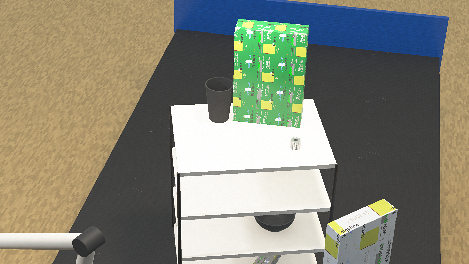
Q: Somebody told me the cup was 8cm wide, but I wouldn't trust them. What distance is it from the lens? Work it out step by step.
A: True size ≈ 6.4 cm
Endpoints: (207, 100), (231, 100)
Apparent size = 231 − 207 = 24 px
Focal length ≈ 880 px
Distance from the camera = focal length × true size ÷ apparent size = 880 × 6.4 ÷ 24 = 234.7 cm
